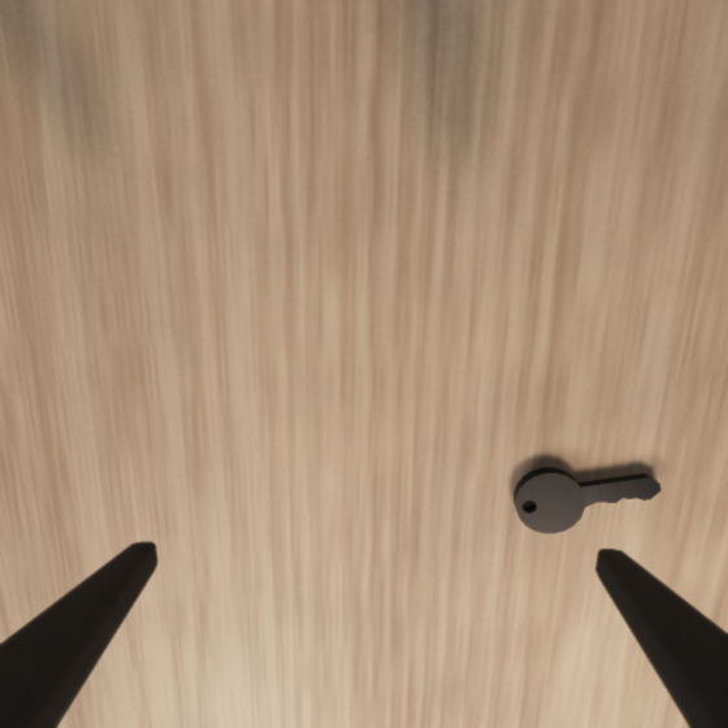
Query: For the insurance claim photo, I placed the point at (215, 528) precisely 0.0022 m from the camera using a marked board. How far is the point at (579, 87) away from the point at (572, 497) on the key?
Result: approximately 0.105 m
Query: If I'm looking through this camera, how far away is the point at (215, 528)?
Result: I think there's been a mix-up: it looks like 0.166 m, not 0.0022 m.
